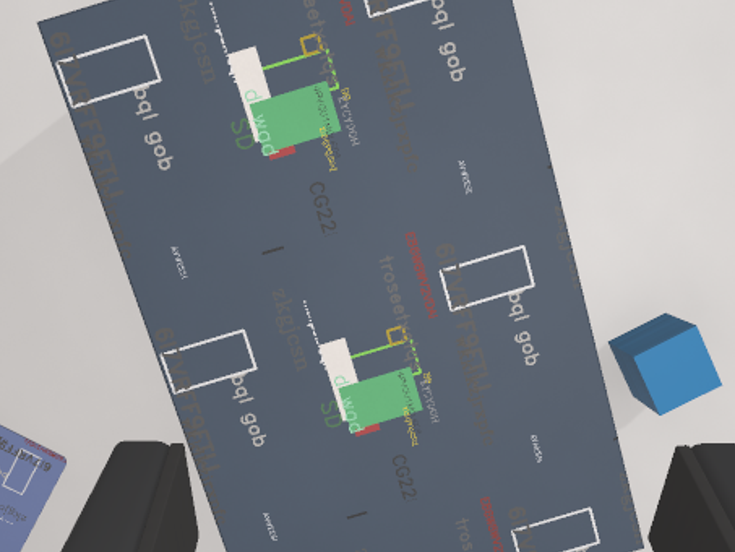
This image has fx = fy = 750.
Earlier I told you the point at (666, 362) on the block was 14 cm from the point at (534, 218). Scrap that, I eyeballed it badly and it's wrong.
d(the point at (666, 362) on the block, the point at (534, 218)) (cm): 12
